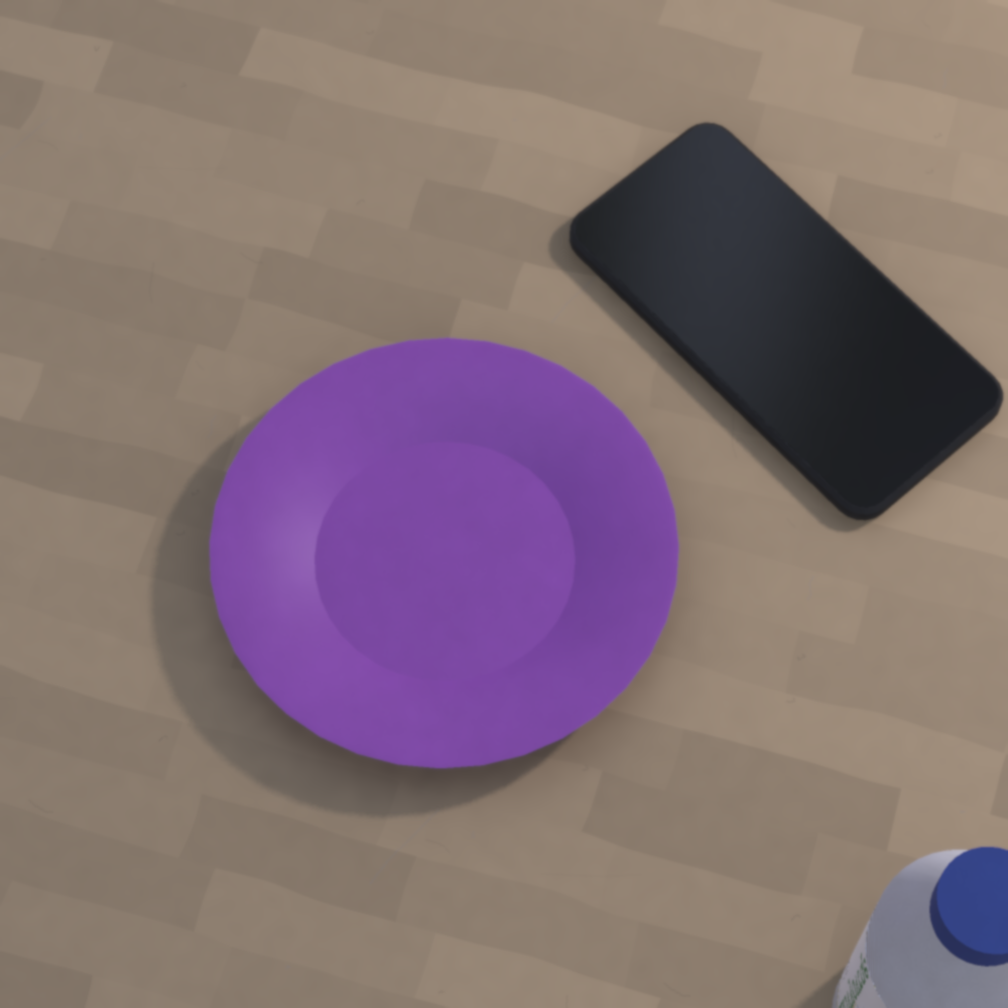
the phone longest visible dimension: 157mm.
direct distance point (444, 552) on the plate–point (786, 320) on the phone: 150mm.
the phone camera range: 922mm.
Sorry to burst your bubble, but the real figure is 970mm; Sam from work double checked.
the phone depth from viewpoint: 970mm.
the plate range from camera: 934mm.
